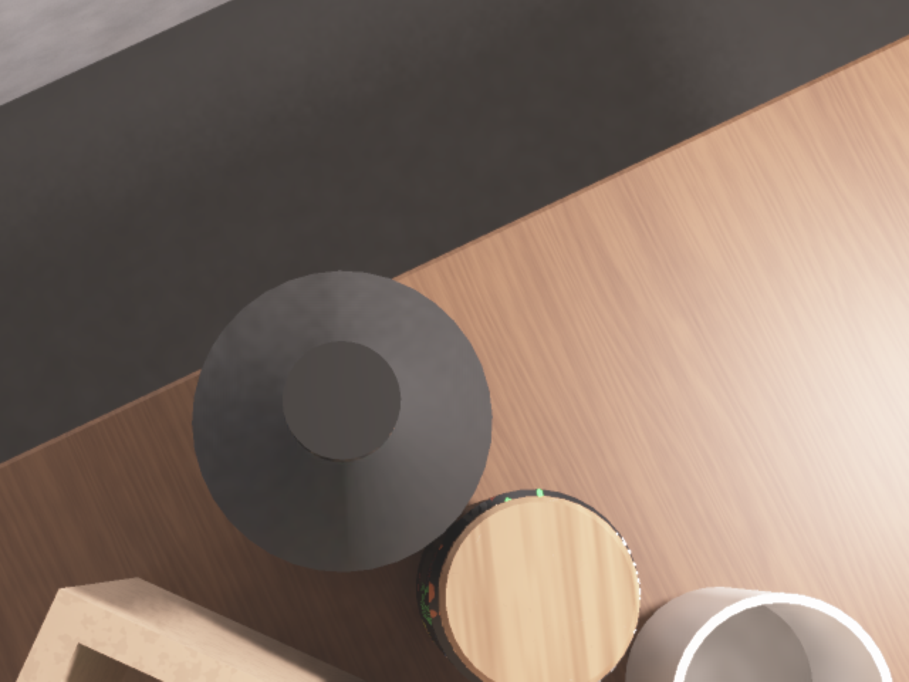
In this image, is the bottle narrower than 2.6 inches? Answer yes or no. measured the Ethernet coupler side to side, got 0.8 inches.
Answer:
no
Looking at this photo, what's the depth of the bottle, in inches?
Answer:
It's 19.6 inches away.
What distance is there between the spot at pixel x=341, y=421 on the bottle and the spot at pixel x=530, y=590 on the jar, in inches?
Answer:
7 inches
